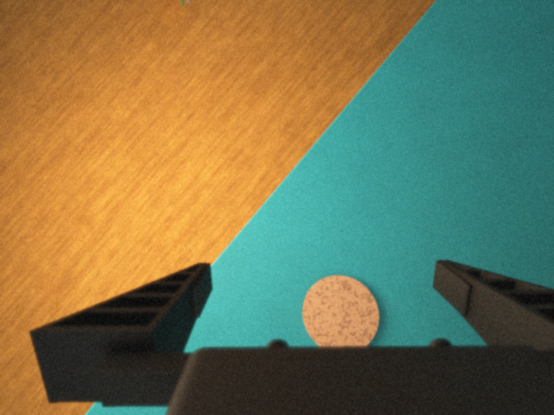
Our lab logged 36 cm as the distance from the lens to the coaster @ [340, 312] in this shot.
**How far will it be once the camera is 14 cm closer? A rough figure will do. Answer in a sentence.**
It works out to 22 cm.

